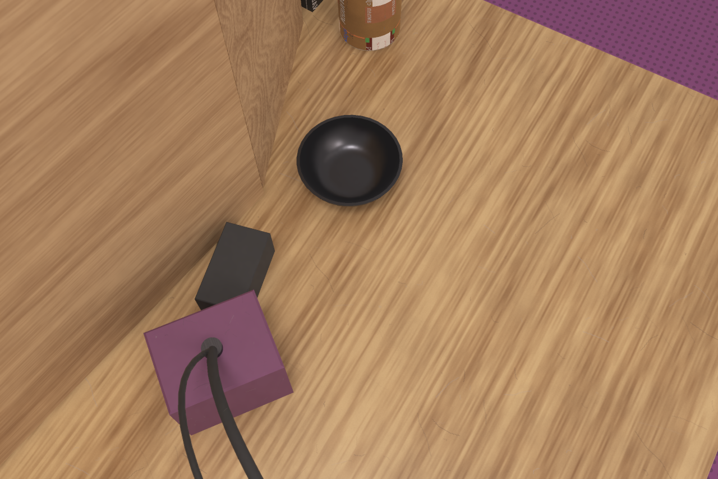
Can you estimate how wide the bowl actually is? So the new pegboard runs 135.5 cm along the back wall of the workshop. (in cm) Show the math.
Depth: about 72.6 cm
Endpoints: (297, 160), (402, 160)
Size in the image = 402 - 297 = 105 px
Focal length: about 760 px
Actual size = depth * size in the image / focal length = 72.6 * 105 / 760 = 10.0 cm
